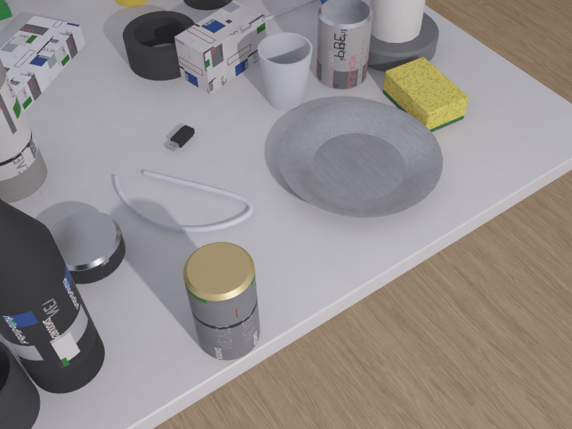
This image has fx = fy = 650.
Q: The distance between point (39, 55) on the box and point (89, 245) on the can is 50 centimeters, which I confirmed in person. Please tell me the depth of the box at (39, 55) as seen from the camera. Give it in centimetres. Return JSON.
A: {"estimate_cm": 126.1}
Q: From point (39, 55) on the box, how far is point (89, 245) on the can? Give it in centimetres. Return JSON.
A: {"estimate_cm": 50}
